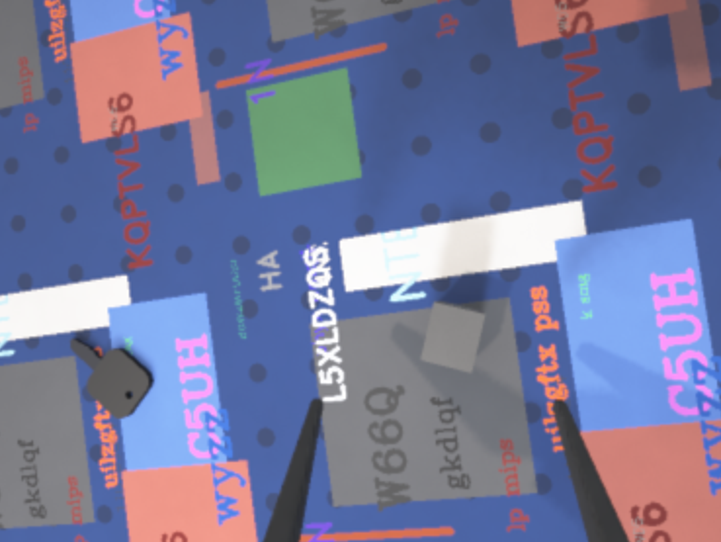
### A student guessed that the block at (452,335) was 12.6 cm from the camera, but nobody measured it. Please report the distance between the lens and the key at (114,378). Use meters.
0.206

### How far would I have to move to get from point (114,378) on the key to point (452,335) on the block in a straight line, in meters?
0.162

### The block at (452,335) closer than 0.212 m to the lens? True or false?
true

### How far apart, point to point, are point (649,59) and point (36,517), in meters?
0.347

